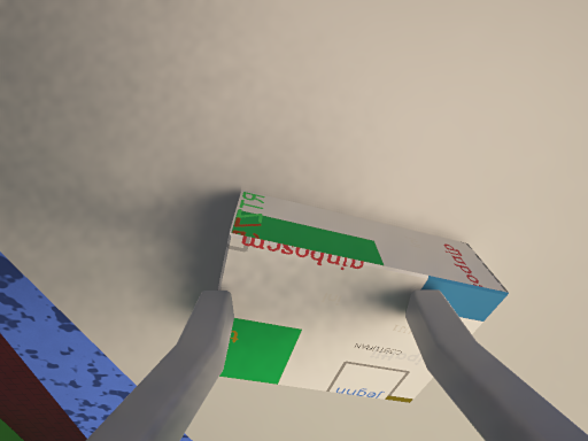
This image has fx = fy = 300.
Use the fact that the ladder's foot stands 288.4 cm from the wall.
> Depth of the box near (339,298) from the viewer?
10.3 cm.
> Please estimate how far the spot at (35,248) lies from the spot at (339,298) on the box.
12.6 cm.
